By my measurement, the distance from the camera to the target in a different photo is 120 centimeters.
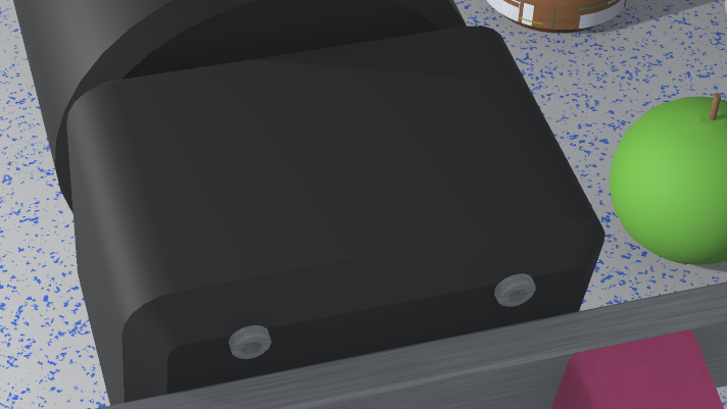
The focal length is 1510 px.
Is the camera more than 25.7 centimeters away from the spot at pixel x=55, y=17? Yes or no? No
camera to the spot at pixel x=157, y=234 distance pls 18 centimeters from the camera.
